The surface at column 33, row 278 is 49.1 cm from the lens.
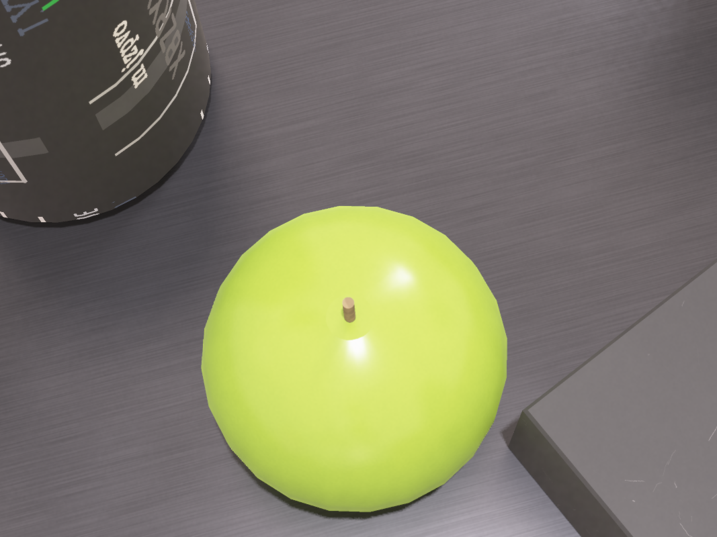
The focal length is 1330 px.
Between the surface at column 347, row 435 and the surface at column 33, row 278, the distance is 16.3 cm.
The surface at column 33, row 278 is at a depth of 49.1 cm.
